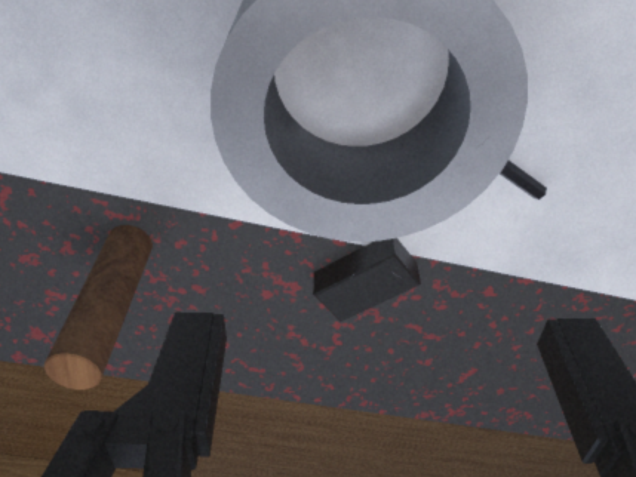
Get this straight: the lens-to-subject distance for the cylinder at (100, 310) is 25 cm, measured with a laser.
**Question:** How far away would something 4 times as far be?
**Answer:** 100 cm.

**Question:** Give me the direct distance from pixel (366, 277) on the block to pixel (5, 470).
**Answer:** 187.8 cm.

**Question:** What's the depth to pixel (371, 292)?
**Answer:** 29.7 cm.

